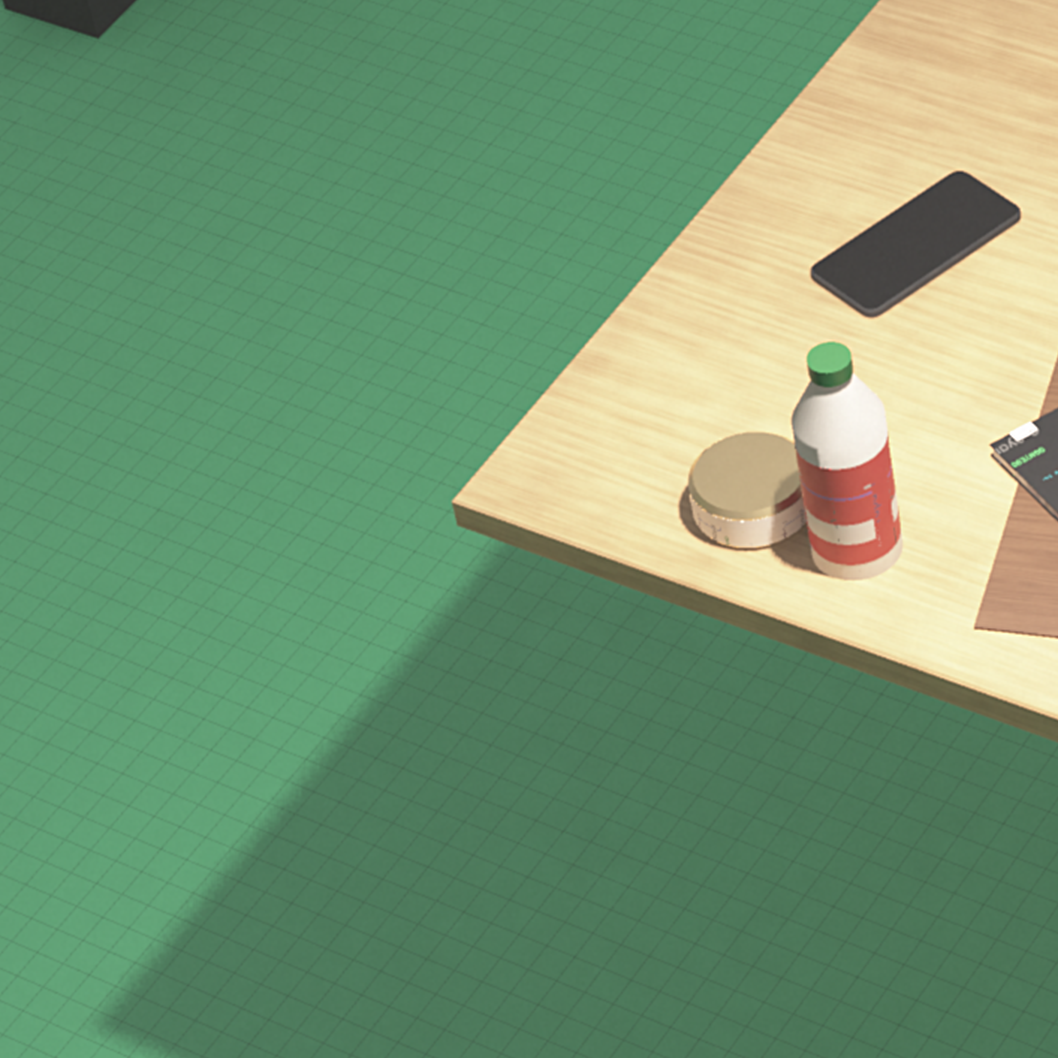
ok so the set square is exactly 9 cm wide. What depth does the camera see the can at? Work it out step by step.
Actual span ≈ 7.4 cm
Endpoints: (691, 499), (799, 481)
Apparent span = √((799 − 691)² + (499 − 481)²) = 109 px
Focal length ≈ 4690 px
Distance = focal length × actual span ÷ apparent span = 4690 × 7.4 ÷ 109 = 318.4 cm
